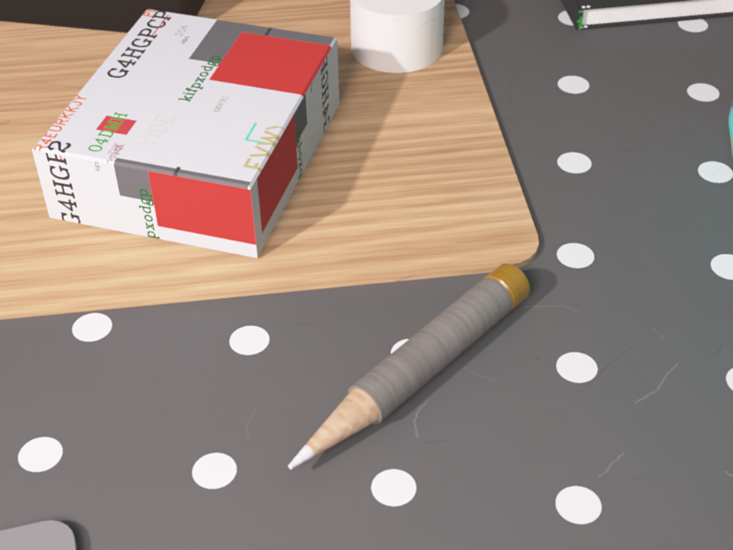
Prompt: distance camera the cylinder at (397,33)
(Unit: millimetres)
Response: 421mm

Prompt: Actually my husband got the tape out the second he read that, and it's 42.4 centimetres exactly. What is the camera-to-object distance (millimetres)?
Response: 424mm

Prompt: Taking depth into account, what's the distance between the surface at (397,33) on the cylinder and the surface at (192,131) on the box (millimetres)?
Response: 100mm

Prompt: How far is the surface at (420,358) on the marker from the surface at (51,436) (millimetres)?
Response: 102mm

